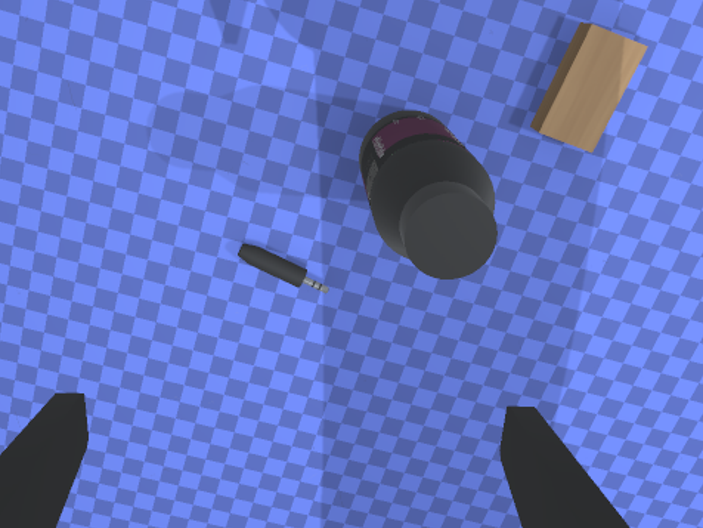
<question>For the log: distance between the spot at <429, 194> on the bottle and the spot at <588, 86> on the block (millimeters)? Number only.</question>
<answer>122</answer>
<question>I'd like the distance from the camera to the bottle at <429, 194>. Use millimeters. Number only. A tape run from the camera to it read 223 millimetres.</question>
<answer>223</answer>
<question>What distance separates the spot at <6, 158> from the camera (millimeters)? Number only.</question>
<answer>310</answer>
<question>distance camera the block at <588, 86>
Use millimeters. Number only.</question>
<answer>301</answer>
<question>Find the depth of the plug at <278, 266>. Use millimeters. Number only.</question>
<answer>329</answer>
